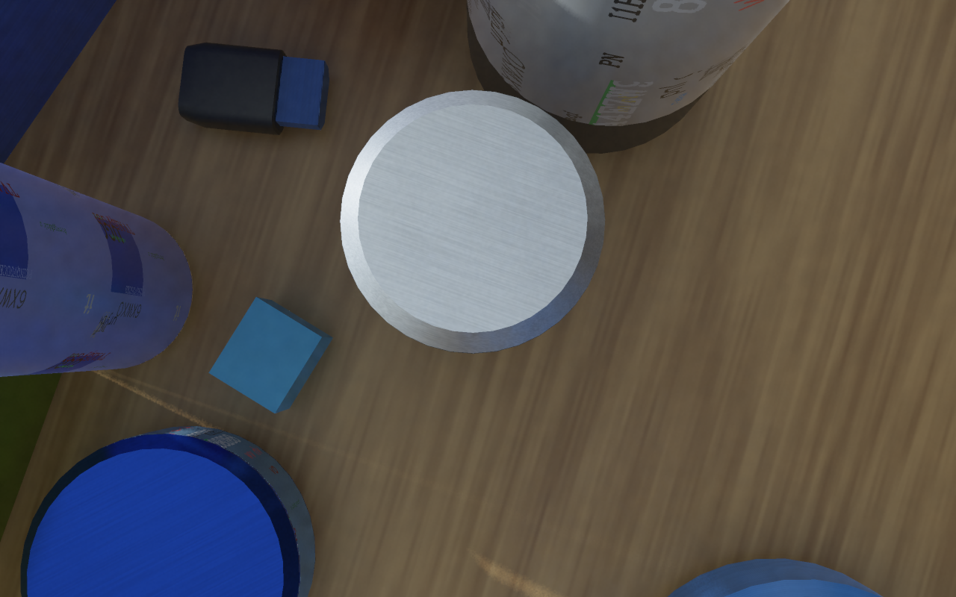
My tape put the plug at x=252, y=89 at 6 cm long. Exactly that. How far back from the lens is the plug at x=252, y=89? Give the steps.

Real size = 6.0 cm (as stated)
Edges: (181, 82), (327, 97)
Size in pixels = √((327 - 181)² + (97 - 82)²) = 147 px
Focal length ≈ 900 px
Depth = focal length · real size / size in pixels = 900 · 6.0 / 147 = 36.7 cm
